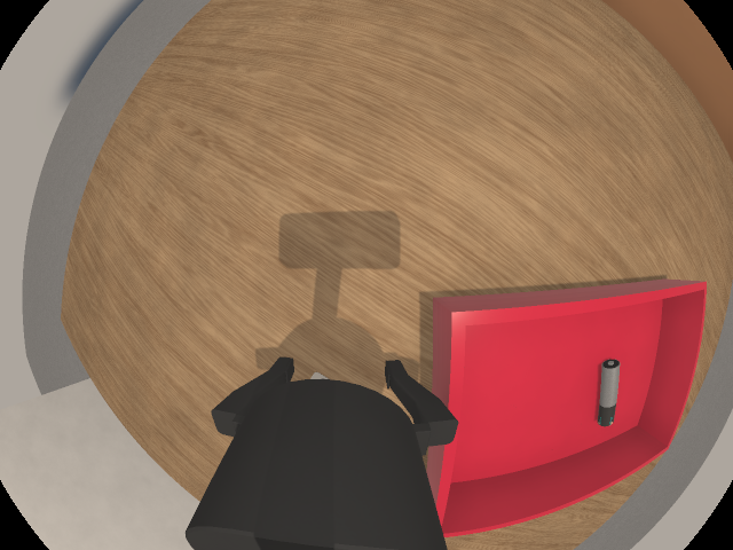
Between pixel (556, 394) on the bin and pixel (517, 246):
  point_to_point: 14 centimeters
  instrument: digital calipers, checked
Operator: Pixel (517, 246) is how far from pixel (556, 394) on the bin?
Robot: 14 centimeters
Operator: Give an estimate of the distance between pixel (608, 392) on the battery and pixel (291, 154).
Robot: 36.2 centimeters
